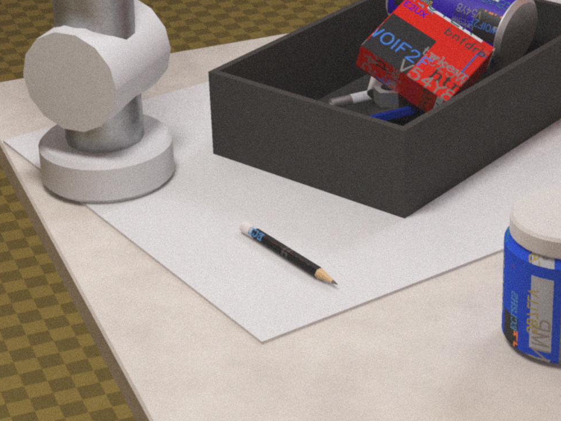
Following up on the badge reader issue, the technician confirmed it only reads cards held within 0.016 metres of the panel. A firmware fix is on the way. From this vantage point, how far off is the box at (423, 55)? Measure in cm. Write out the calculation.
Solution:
True size ≈ 9.0 cm
Edges: (379, 26), (469, 86)
Apparent size = sqrt((469 - 379)^2 + (86 - 26)^2) = 108 px
Focal length ≈ 1670 px
Distance from the camera = focal length * true size / apparent size = 1670 * 9.0 / 108 = 139.2 cm
